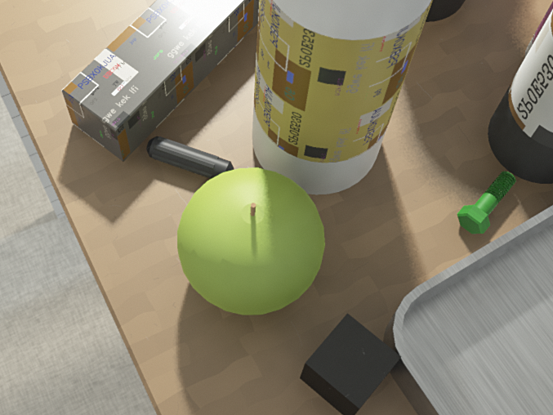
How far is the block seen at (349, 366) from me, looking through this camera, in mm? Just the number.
404
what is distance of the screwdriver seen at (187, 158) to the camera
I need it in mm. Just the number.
469
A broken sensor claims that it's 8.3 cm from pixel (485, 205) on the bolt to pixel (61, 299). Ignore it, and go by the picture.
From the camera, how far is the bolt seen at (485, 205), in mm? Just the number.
467
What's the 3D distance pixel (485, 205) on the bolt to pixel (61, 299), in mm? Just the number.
1075
